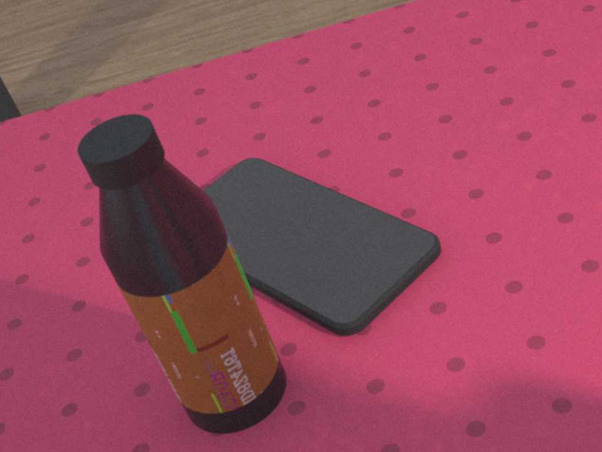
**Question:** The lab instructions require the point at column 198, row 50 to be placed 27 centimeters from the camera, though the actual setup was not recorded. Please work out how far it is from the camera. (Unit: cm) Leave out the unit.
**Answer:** 217

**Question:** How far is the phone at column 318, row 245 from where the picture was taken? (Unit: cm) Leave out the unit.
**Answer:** 52.6

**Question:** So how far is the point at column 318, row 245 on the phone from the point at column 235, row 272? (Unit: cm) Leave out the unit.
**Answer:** 11.2

